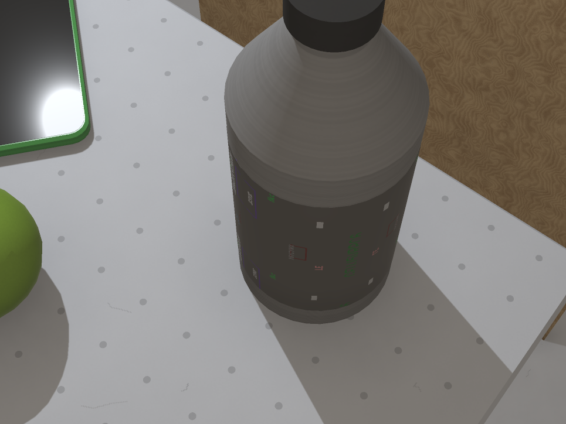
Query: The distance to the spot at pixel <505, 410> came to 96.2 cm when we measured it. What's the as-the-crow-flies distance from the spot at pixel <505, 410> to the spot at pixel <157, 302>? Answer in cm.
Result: Approx. 72.9 cm
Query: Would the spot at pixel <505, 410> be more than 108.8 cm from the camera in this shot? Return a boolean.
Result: False
